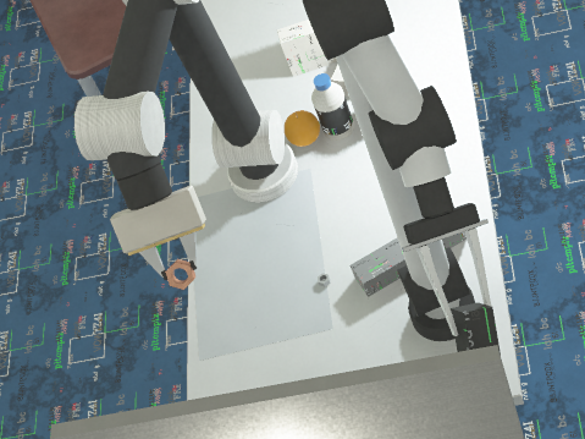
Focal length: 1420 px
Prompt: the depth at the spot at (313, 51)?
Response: ~267 centimetres

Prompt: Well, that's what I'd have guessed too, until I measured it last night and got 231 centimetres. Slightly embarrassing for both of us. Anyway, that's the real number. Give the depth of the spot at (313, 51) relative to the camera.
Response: 231 centimetres

